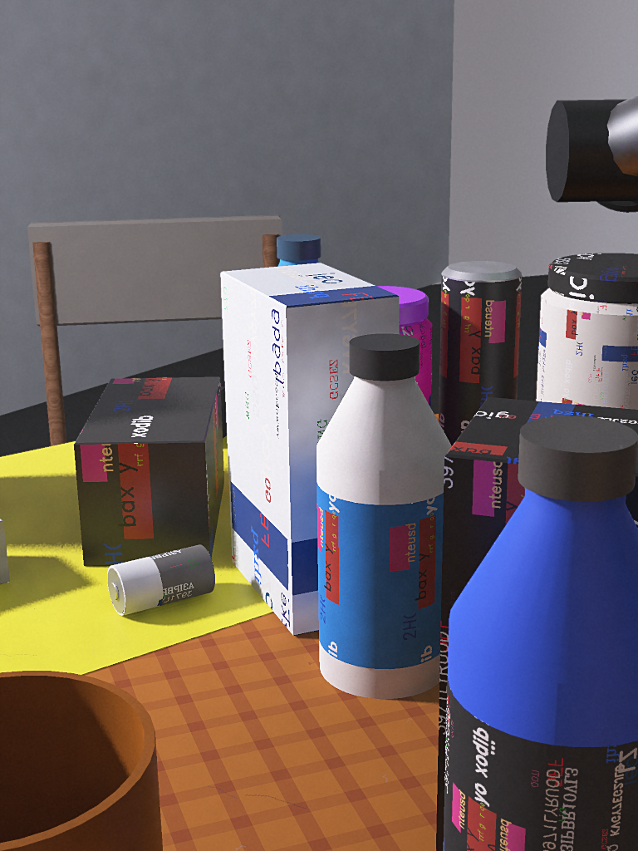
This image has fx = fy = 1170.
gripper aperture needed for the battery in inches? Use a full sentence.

The width of the battery is 1 in.

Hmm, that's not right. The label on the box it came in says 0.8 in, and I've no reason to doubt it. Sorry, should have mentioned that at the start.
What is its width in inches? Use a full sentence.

The span of the battery from edge to edge is 0.8 in.

